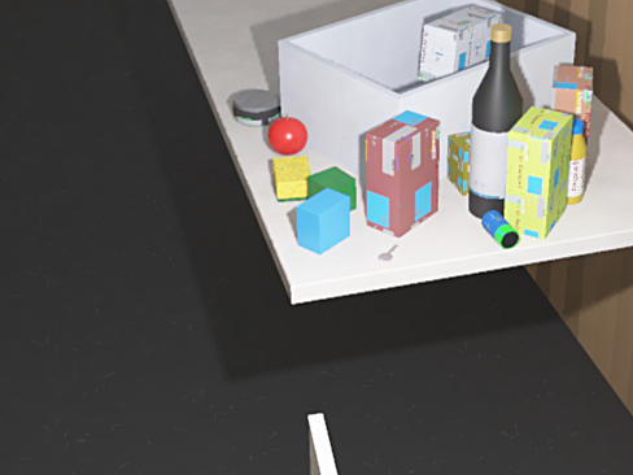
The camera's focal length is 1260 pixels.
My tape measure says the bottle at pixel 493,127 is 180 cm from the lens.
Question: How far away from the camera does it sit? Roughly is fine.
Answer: 180 cm

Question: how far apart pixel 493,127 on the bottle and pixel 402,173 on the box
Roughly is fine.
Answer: 15 cm

